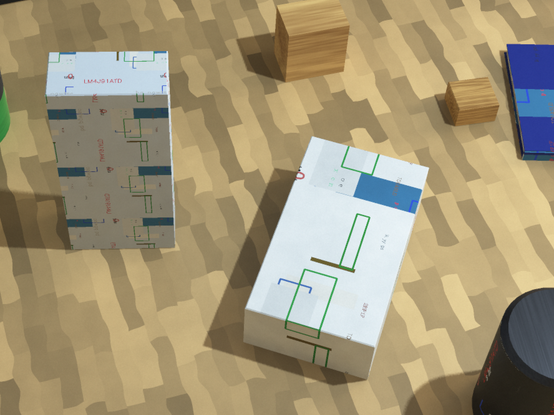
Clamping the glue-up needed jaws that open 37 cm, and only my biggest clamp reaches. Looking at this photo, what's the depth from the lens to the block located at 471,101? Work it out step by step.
True size ≈ 4.0 cm
Edges: (447, 104), (496, 98)
Size in the image = √((496 − 447)² + (104 − 98)²) = 49 px
Focal length ≈ 1160 px
Depth = focal length × true size ÷ size in the image = 1160 × 4.0 ÷ 49 = 94.7 cm
